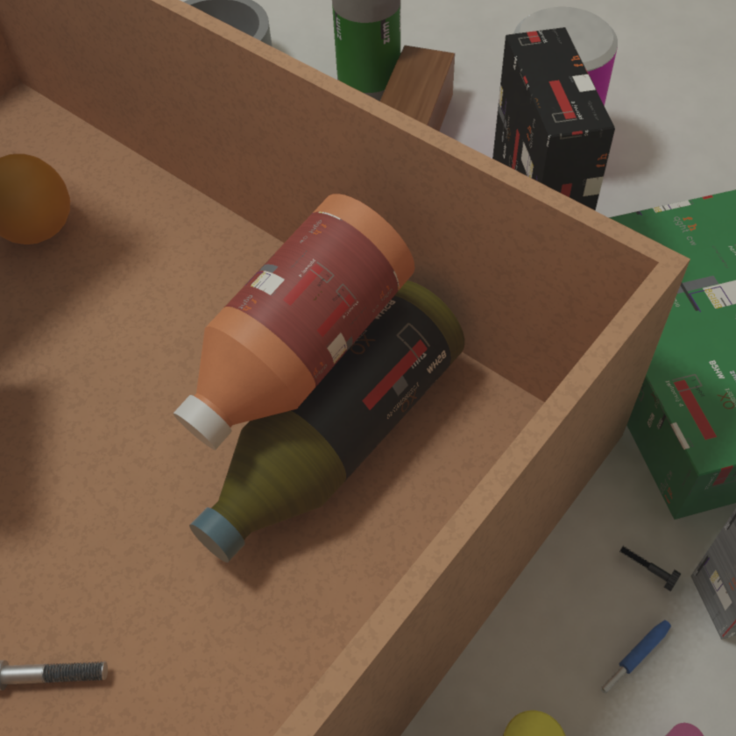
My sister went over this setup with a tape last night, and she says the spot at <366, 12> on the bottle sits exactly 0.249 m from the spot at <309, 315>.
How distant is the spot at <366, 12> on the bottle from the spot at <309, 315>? 0.249 m
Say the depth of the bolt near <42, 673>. 0.38 m
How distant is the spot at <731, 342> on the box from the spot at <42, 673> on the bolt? 0.335 m
